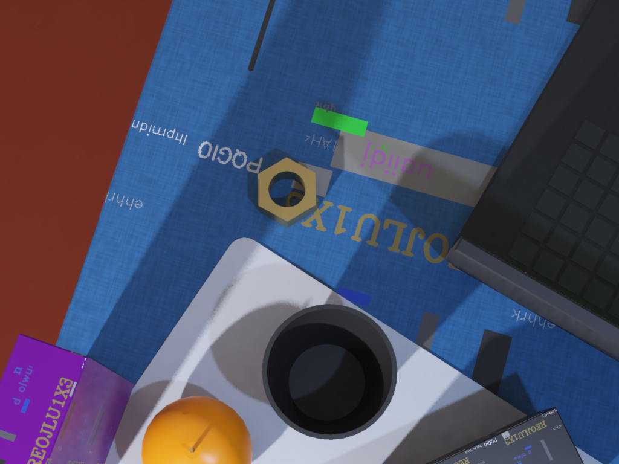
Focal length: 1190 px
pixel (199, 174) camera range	82.2 centimetres.
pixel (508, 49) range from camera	84.2 centimetres.
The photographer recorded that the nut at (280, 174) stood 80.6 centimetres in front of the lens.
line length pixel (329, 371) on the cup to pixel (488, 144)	19.3 centimetres.
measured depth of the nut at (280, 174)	80.6 centimetres.
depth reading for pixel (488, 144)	82.8 centimetres.
